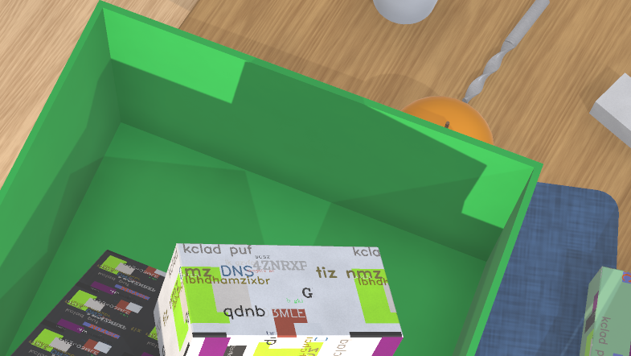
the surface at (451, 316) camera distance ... 99 cm.
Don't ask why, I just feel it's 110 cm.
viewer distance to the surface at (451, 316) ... 99 cm.
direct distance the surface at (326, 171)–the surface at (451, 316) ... 14 cm.
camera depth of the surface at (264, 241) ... 100 cm.
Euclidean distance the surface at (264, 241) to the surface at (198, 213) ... 5 cm.
